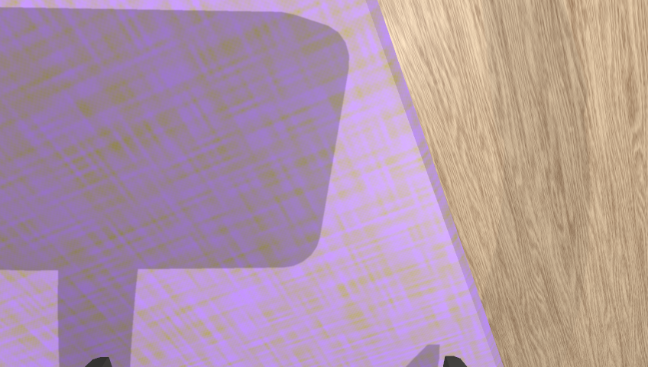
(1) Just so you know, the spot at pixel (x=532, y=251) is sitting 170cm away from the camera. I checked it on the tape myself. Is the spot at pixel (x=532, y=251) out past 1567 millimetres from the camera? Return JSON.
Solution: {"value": true}
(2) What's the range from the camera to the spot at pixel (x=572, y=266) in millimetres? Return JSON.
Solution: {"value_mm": 1747}
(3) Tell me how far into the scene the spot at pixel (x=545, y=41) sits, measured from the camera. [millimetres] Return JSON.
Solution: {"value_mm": 1326}
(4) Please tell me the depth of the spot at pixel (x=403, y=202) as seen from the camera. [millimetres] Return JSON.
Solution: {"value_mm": 140}
